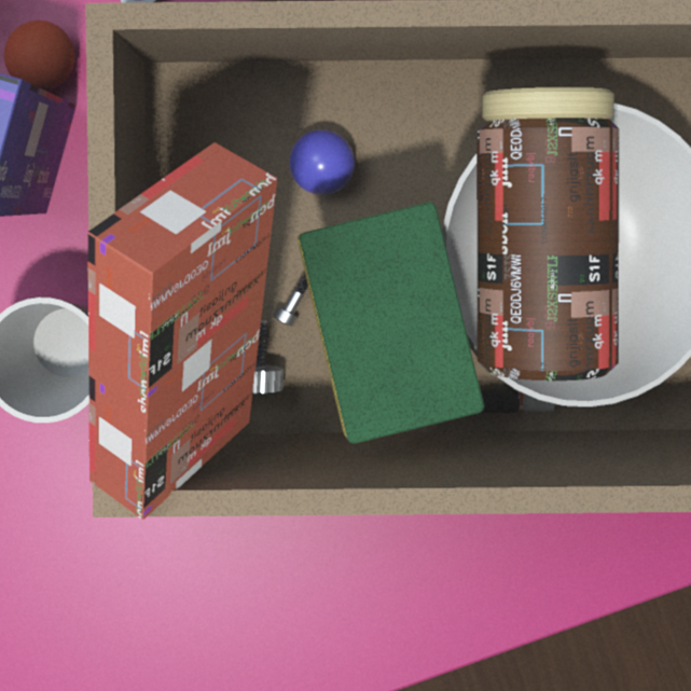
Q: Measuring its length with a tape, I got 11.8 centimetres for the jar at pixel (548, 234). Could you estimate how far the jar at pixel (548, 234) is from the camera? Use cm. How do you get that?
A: Real span ≈ 11.8 cm, as given
Opposite edges: (548, 87), (548, 379)
Apparent span = 379 − 87 = 292 px
Focal length ≈ 1370 px
Distance = focal length × real span ÷ apparent span = 1370 × 11.8 ÷ 292 = 55.4 cm
